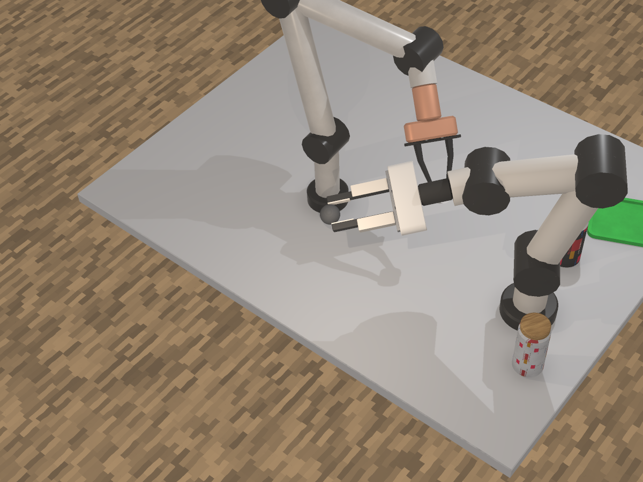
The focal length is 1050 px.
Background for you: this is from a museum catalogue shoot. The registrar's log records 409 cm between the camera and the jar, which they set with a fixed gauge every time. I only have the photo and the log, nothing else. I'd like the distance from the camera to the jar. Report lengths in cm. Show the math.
Distance ≈ 409.0 cm (given)
Answer: 409.0 cm
